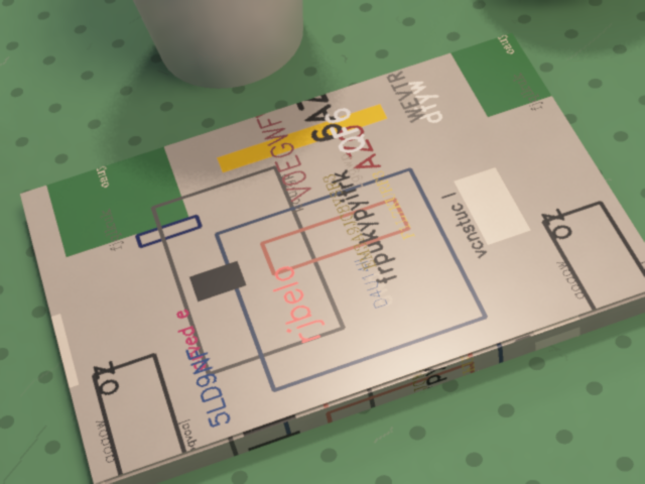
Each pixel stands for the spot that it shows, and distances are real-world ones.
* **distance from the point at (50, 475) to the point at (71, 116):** 6.2 inches
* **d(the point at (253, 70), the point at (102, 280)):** 4.2 inches
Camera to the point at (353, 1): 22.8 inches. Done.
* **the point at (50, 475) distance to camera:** 18 inches
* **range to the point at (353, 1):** 22.8 inches
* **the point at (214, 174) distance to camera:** 20.3 inches
